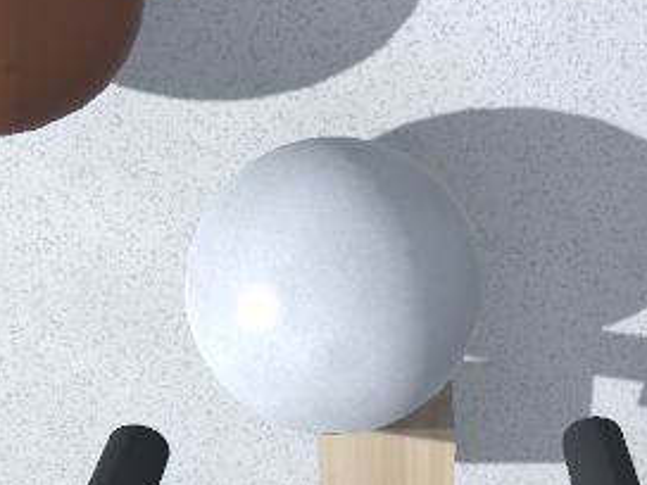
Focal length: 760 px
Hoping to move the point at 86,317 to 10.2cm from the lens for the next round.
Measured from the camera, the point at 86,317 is 22.3cm away.
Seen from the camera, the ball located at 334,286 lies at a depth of 14.1cm.
